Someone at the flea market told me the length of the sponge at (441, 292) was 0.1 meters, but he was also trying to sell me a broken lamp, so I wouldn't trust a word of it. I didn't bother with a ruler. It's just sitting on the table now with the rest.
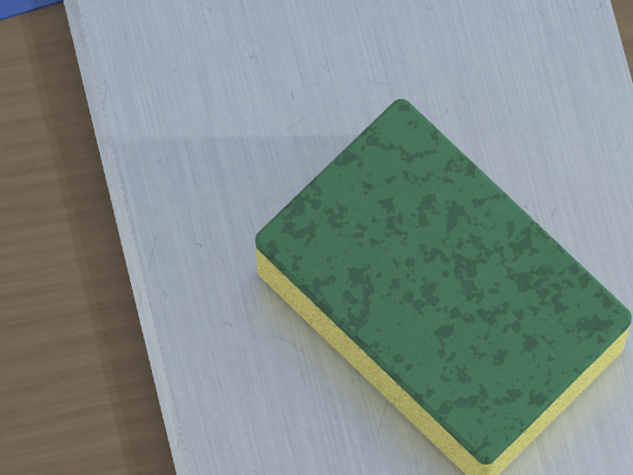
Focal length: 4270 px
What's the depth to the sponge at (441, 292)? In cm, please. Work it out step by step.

Physical span ≈ 9.7 cm
Edges: (319, 173), (564, 408)
Apparent span = √((564 - 319)² + (408 - 173)²) = 339 px
Depth = focal length · physical span / apparent span = 4270 · 9.7 / 339 = 122.2 cm
